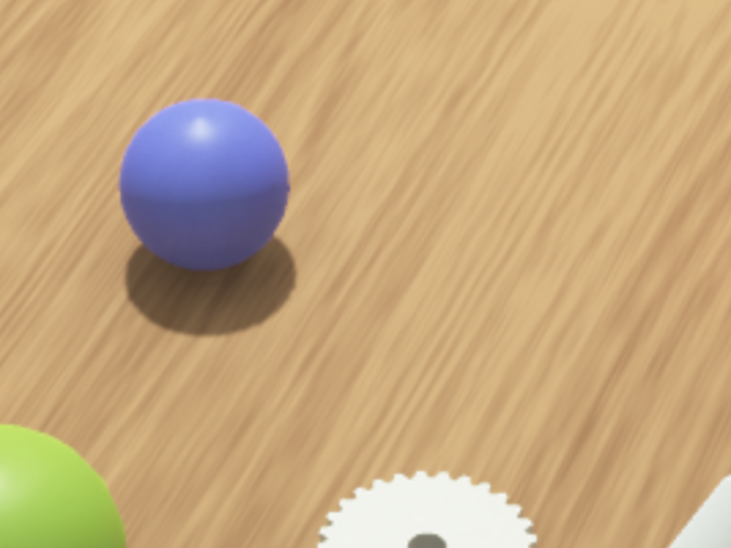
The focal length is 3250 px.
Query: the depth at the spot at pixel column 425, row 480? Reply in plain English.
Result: Estimated at 870 mm.
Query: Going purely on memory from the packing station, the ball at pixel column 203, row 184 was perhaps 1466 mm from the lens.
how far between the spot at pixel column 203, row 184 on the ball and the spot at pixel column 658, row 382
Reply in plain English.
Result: They're about 139 mm apart.
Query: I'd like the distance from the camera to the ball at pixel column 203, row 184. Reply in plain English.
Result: About 921 mm.
